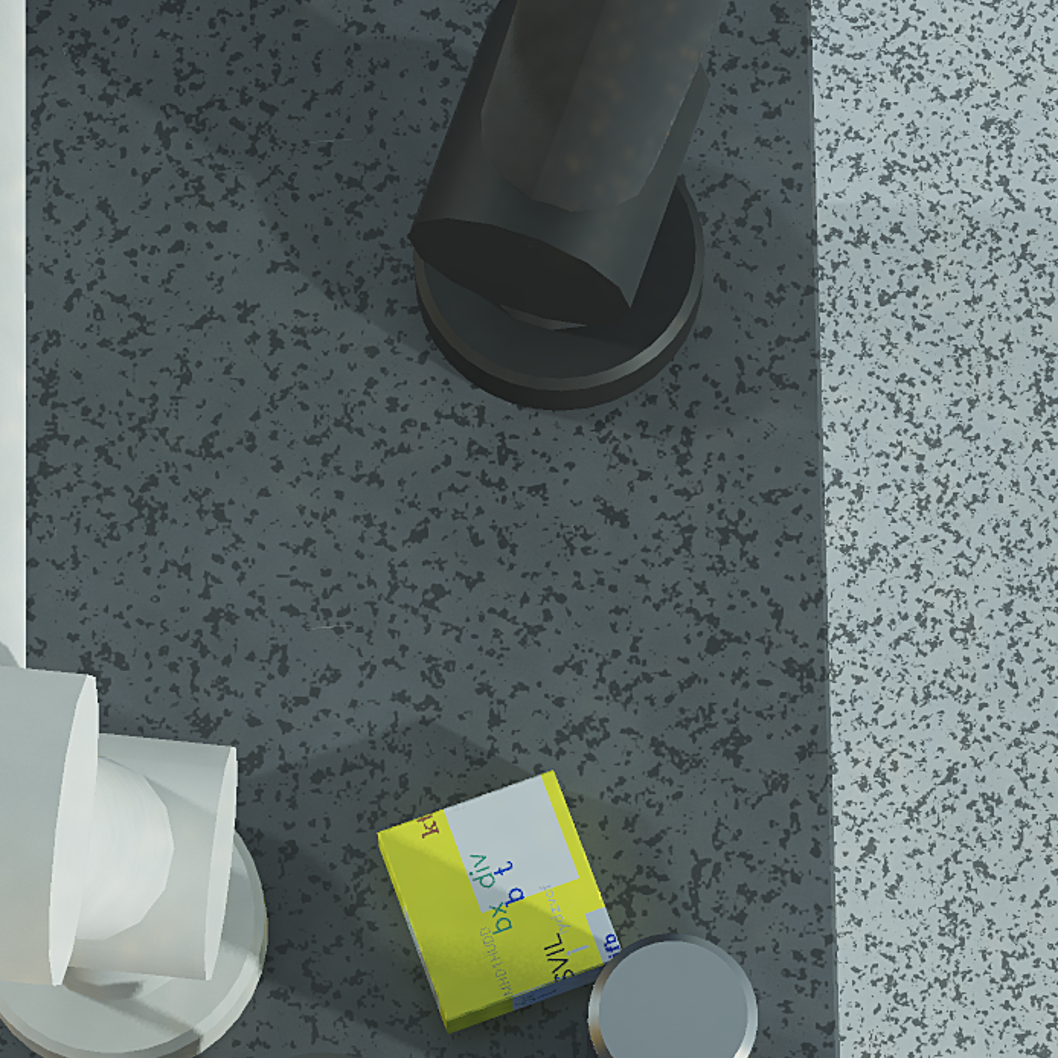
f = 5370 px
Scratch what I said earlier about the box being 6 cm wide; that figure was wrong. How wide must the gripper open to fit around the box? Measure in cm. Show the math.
Distance from the camera: about 219.3 cm
Opposite edges: (412, 933), (588, 869)
Apparent size = sqrt((588 - 412)^2 + (933 - 869)^2) = 187 px
True size = distance from the camera * apparent size / focal length = 219.3 * 187 / 5370 = 7.6 cm
